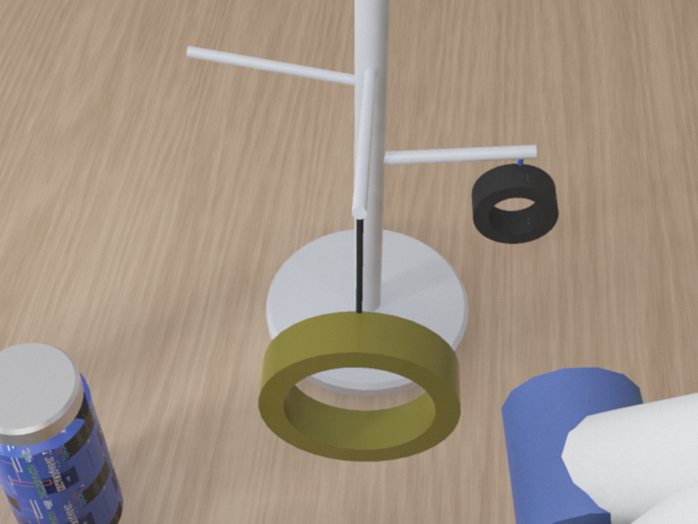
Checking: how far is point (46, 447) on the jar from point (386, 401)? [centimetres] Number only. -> 23.7
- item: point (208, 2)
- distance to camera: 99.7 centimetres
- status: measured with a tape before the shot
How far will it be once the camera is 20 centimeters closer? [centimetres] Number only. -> 79.7
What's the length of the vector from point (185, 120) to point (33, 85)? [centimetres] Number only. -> 13.5
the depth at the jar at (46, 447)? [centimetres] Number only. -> 57.5
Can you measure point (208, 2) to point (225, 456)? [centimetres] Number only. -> 45.5
